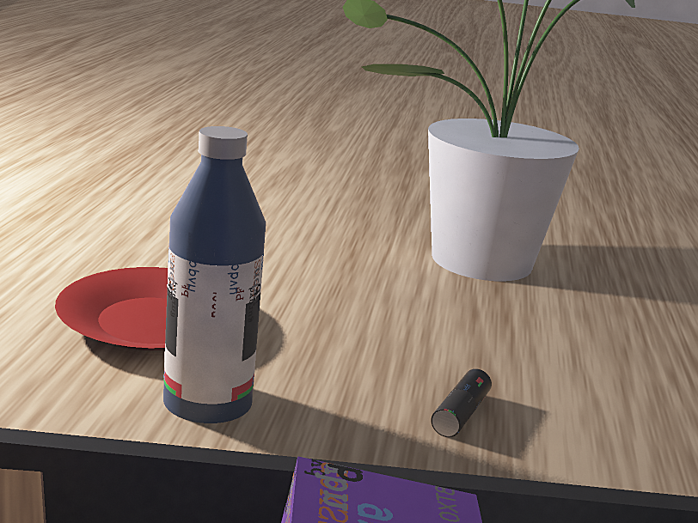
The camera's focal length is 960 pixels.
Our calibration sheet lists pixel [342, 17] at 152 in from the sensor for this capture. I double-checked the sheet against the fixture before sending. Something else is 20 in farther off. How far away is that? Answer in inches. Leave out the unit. 172
